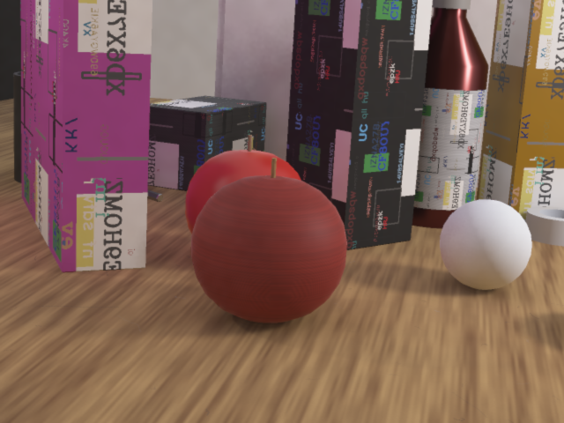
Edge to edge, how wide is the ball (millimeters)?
roughly 53 mm

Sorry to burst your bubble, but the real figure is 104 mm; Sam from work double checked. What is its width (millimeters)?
104 mm

